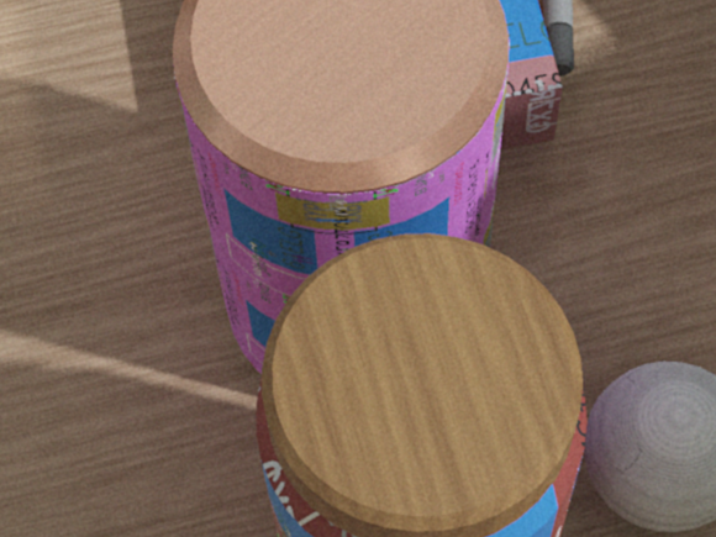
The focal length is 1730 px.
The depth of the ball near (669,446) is 38.5 cm.
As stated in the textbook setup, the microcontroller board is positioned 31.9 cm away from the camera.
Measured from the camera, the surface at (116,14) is 48.5 cm away.
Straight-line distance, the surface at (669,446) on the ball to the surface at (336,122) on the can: 11.6 cm.
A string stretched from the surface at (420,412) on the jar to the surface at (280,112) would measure 6.8 cm.
